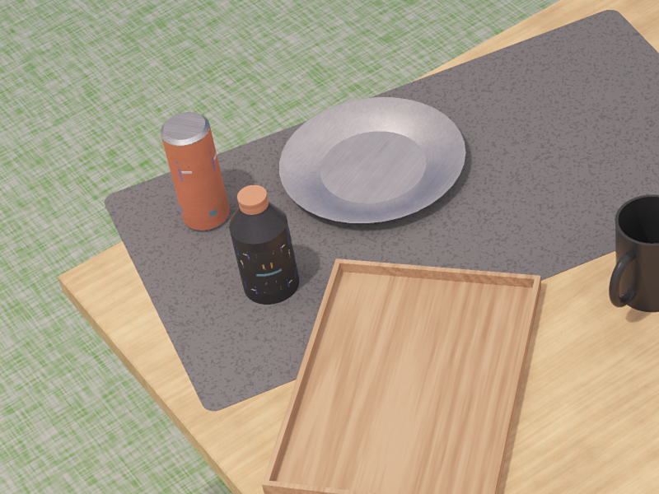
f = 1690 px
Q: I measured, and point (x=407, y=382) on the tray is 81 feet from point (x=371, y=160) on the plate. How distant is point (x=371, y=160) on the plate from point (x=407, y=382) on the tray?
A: That 81 feet doesn't fit this picture. I'd estimate 1.1 feet.
